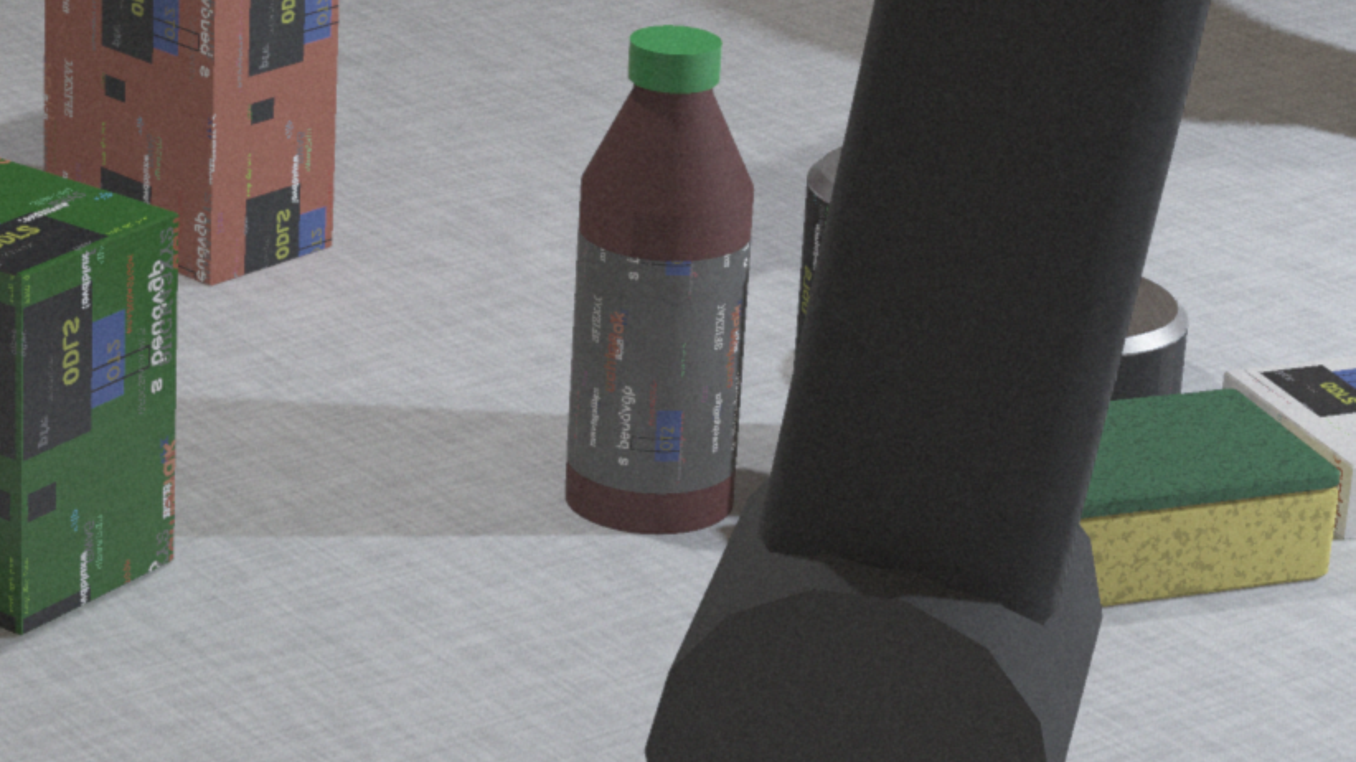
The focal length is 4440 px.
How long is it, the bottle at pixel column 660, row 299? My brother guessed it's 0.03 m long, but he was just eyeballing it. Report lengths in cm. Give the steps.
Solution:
Depth ~ 145.2 cm
Opposite edges: (647, 534), (676, 25)
Apparent size = sqrt((676 - 647)**2 + (534 - 25)**2) = 510 px
Real size = depth * apparent size / focal length = 145.2 * 510 / 4440 = 16.7 cm
